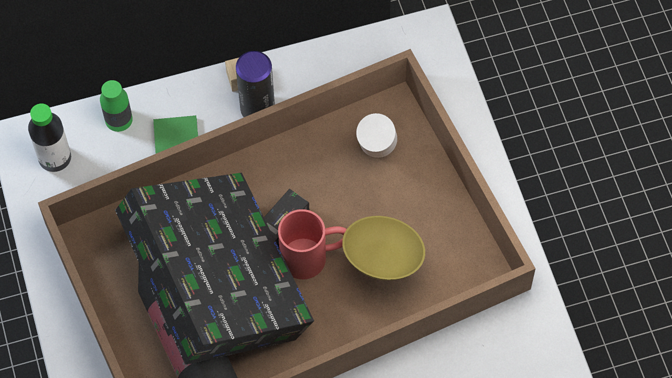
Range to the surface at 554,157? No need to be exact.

3.4 meters

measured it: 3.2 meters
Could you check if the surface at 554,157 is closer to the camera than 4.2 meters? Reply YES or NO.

YES

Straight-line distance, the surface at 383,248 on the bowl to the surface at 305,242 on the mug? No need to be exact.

0.1 meters

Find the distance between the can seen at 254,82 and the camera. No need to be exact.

2.5 meters

